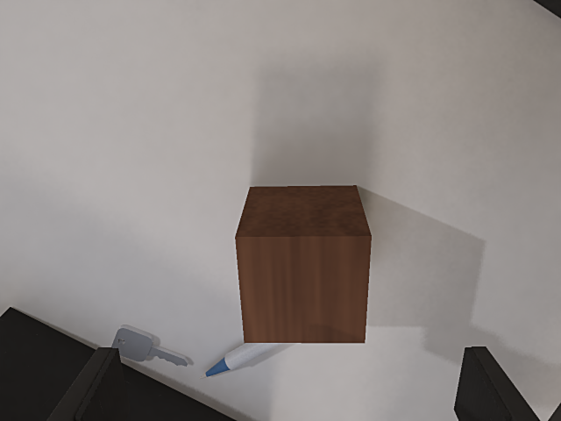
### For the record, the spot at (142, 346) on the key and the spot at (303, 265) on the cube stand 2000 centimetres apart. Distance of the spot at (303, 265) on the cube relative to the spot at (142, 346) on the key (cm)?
I think there's been a mix-up: it looks like 12.8 centimetres, not 2000 centimetres.

